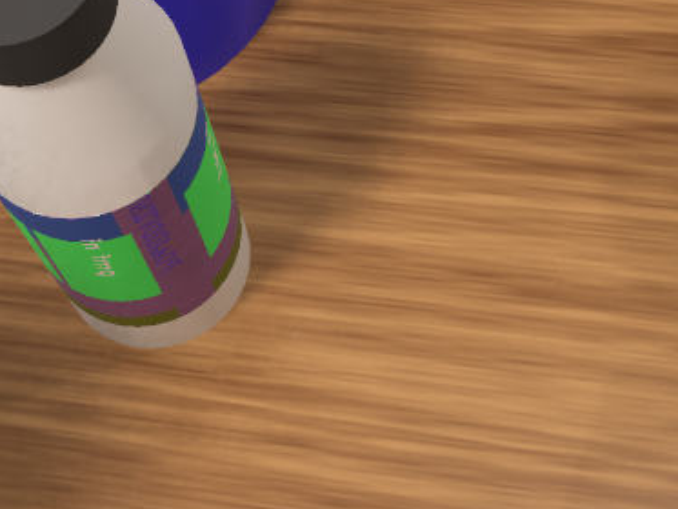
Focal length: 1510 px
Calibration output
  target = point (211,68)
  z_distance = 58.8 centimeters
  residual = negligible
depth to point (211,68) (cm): 58.8
